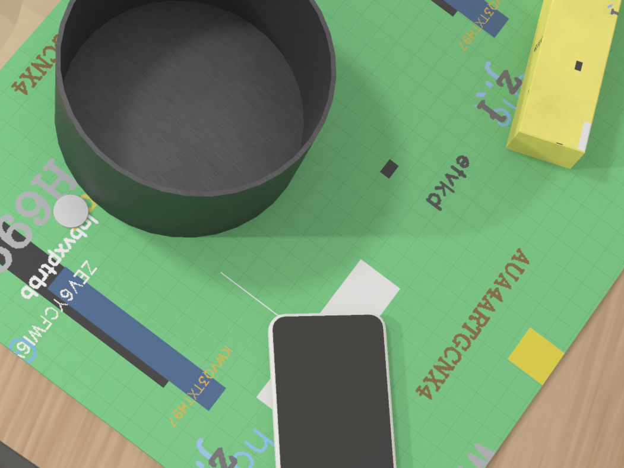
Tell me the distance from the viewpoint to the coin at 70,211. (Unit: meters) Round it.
around 1.19 meters

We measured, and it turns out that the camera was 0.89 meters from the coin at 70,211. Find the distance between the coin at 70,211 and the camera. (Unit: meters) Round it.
0.89 meters

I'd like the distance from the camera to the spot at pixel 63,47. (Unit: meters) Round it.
around 0.86 meters

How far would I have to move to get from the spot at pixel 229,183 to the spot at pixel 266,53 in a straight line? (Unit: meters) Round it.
around 0.07 meters

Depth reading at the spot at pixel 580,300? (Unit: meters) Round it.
around 0.92 meters

